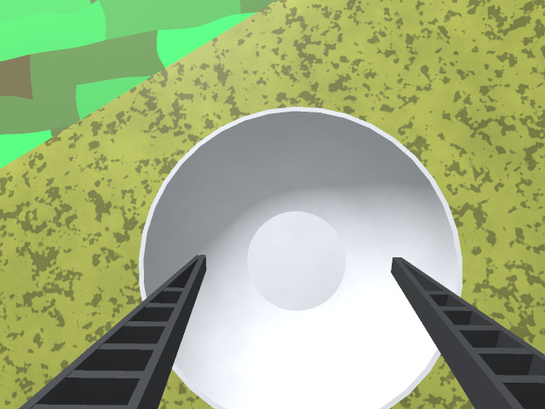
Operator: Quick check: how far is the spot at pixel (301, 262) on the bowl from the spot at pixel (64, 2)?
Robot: 33.5 cm.
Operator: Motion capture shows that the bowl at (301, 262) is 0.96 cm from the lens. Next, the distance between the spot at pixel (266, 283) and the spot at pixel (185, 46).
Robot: 22.6 cm.
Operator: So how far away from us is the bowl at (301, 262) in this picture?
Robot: About 28.9 cm, going by the photo. Is 0.96 cm a typo?
